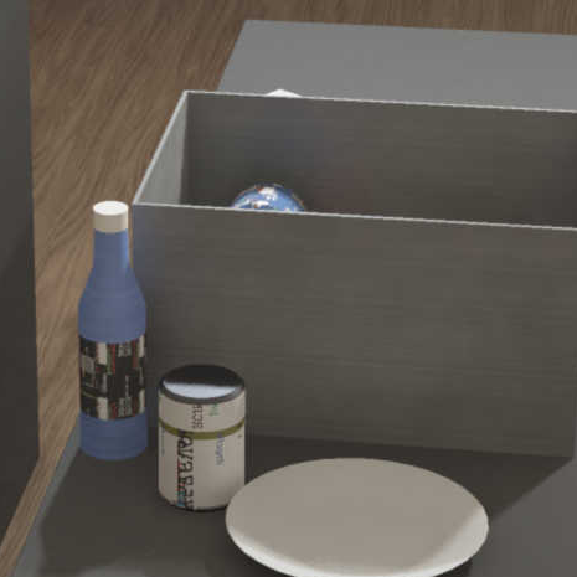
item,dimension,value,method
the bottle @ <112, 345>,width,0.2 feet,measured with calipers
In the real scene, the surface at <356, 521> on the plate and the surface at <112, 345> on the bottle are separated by 0.9 feet, point to point.
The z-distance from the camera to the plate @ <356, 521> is 7.6 feet.
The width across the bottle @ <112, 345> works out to 0.2 feet.
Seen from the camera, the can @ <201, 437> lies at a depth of 7.6 feet.
